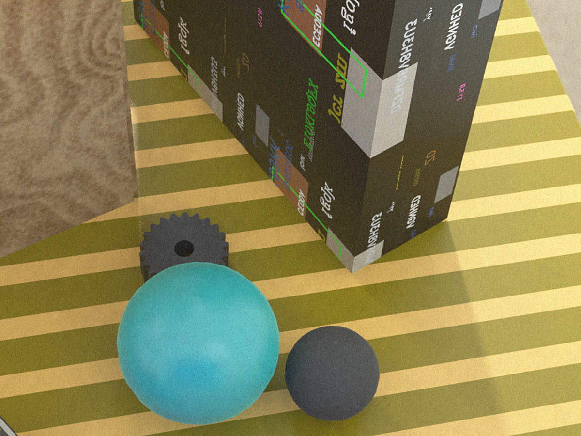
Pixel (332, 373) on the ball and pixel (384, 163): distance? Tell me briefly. About 8.9 cm, straight-line.
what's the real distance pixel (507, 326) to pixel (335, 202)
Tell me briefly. Straight line: 9.7 cm.
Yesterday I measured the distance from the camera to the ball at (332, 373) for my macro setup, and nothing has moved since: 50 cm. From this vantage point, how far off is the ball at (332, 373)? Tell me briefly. The depth is 50 cm.
